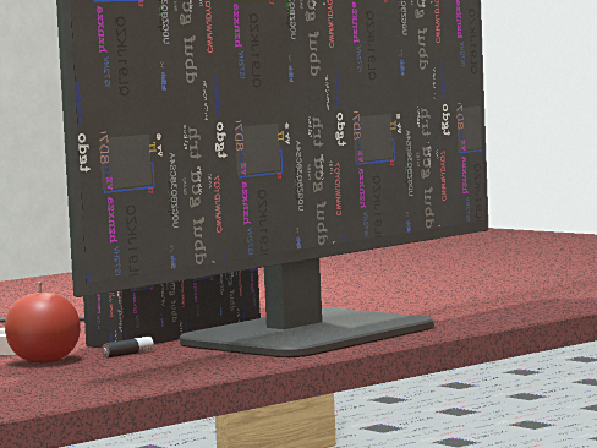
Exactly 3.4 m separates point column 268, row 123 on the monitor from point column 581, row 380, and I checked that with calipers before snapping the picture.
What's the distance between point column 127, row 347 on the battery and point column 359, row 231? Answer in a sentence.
It comes to 0.29 m.
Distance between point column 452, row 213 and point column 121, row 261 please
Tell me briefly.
0.5 m
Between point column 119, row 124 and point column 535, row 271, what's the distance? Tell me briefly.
Straight line: 0.84 m.
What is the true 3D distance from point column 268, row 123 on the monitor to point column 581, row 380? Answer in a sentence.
I get 3.4 m.
